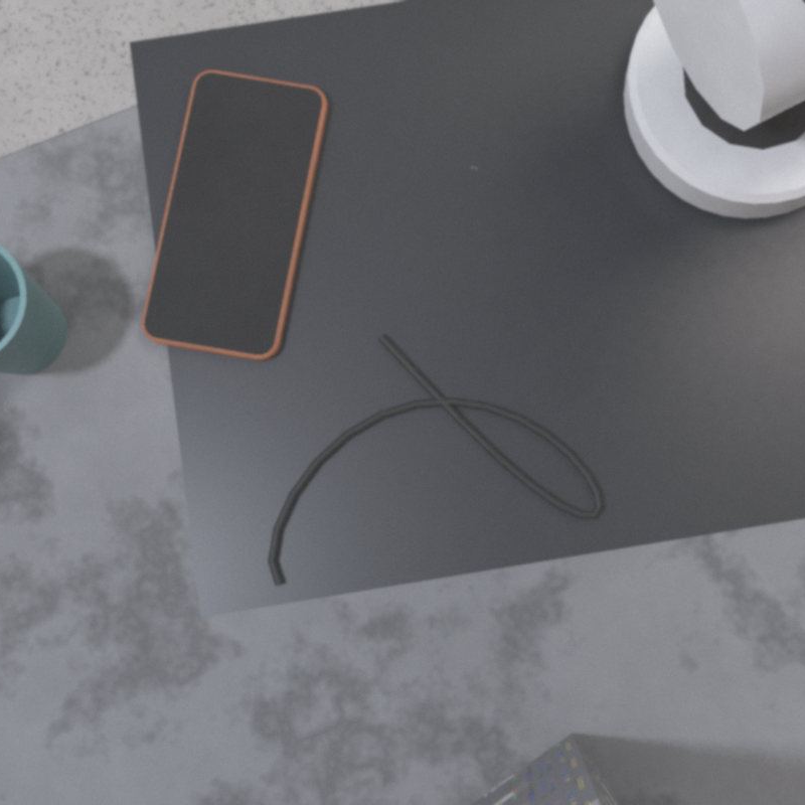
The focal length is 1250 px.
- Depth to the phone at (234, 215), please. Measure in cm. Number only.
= 68.7
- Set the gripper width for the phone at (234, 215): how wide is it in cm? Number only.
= 7.7
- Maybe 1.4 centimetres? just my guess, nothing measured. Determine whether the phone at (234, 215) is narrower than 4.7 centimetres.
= no
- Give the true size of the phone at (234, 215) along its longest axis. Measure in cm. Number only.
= 15.7
